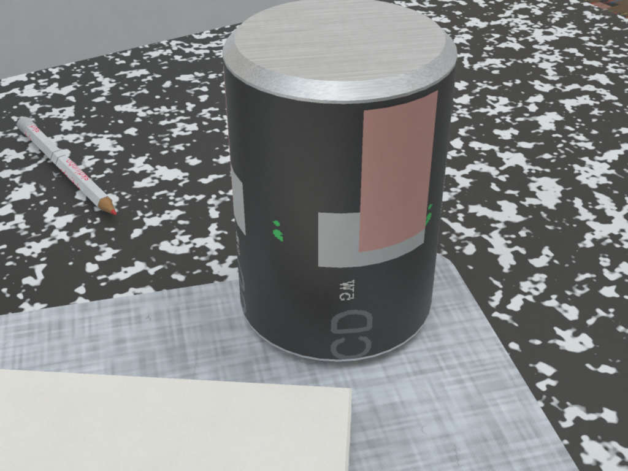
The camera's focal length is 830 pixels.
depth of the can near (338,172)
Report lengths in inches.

The can near (338,172) sits about 9.7 inches away.

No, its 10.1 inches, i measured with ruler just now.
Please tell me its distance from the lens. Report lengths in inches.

10.1 inches from the camera.

